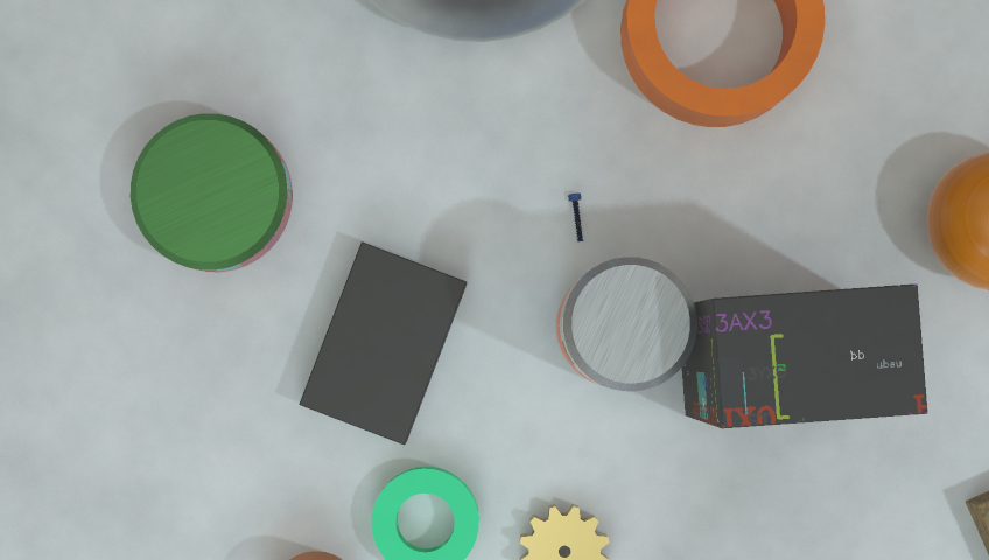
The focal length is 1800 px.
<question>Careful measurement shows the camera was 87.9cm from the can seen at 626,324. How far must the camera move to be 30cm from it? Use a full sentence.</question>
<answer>It works out to 57.9cm.</answer>
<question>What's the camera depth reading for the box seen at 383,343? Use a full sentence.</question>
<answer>Seen from the camera, the box seen at 383,343 lies at a depth of 97.6cm.</answer>
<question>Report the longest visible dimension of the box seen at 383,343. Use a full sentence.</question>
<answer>The overall length of the box seen at 383,343 works out to 9.4cm.</answer>
